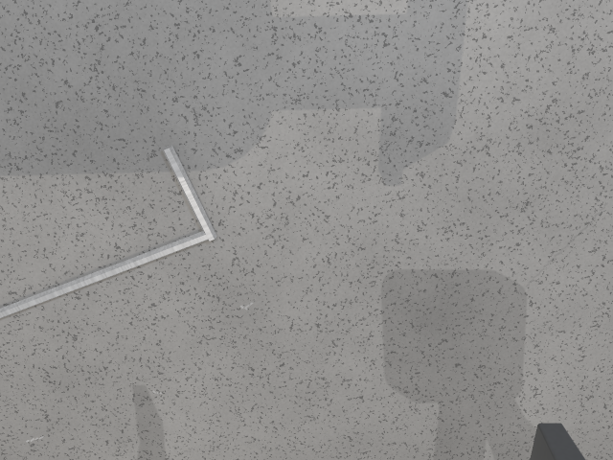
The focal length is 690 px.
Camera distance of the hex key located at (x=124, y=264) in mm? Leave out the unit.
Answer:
208
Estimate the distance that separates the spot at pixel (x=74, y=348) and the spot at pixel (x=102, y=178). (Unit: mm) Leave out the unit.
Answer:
62
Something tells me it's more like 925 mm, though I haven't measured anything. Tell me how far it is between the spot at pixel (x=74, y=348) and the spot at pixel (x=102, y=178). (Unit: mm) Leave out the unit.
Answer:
62
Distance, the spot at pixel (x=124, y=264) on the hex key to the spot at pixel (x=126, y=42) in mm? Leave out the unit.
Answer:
66
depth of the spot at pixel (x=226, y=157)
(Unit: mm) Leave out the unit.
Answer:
198
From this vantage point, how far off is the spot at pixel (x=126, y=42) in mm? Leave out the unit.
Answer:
182
